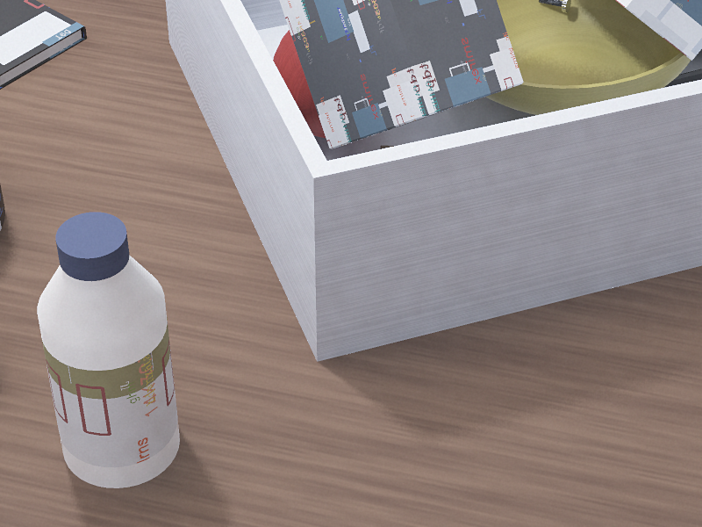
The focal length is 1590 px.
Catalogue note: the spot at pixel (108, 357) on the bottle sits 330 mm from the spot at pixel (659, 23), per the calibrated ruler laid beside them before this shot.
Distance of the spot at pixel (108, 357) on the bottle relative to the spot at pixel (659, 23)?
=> The answer is 330 mm.
